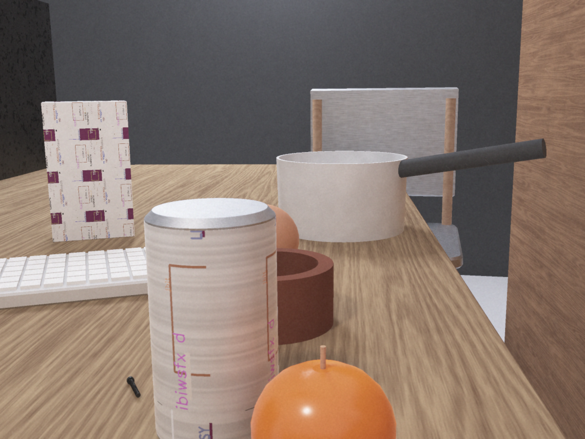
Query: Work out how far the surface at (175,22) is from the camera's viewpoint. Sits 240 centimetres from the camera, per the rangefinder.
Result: It's 240 centimetres away.
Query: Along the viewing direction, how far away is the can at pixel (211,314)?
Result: Depth: 23.9 centimetres.
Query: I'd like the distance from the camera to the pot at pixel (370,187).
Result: Depth: 60.7 centimetres.
